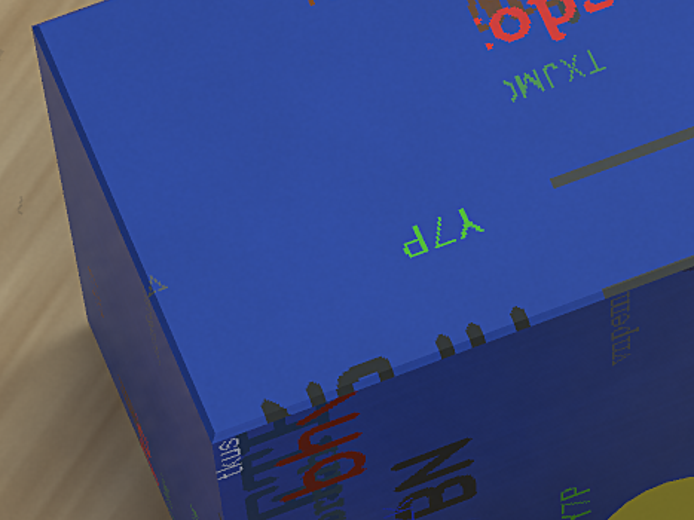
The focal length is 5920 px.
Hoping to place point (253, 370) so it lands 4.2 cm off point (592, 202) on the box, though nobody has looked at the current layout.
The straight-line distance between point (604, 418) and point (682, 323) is 2 cm.
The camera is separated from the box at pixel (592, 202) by 72.5 cm.
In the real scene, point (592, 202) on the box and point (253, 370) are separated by 4.7 cm, point to point.
